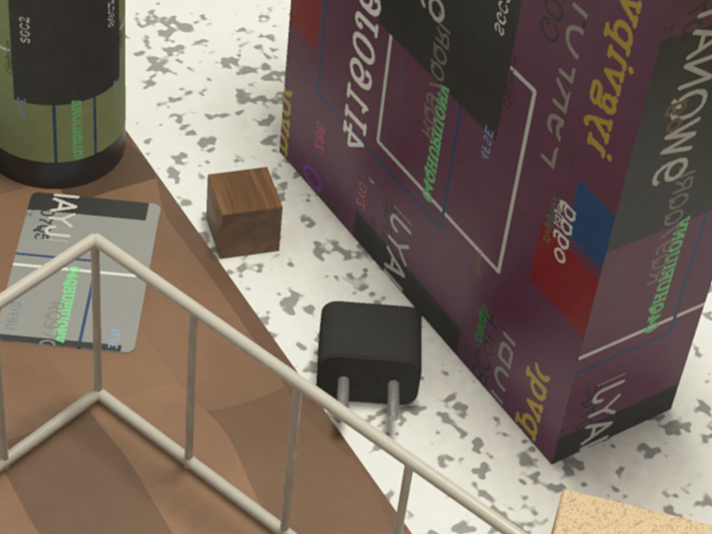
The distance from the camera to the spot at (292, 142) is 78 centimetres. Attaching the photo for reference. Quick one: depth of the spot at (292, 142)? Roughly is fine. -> 78 centimetres
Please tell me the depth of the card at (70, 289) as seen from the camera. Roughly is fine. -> About 72 centimetres
